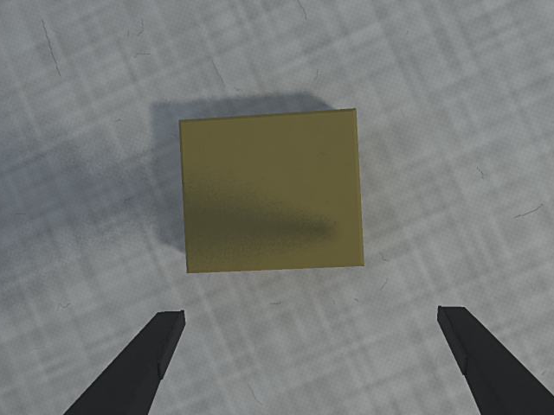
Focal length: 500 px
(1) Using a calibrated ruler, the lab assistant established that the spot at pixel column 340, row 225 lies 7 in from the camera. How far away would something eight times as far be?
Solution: 56 in
